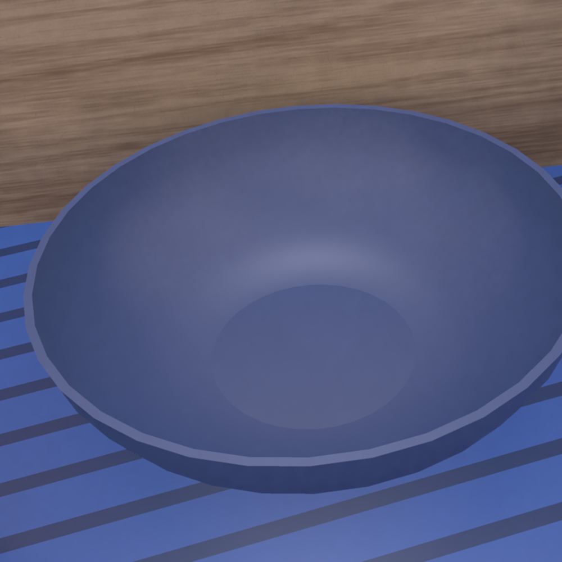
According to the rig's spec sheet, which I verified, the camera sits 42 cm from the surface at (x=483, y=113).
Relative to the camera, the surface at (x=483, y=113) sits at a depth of 42 cm.
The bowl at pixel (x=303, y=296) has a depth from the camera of 38 cm.
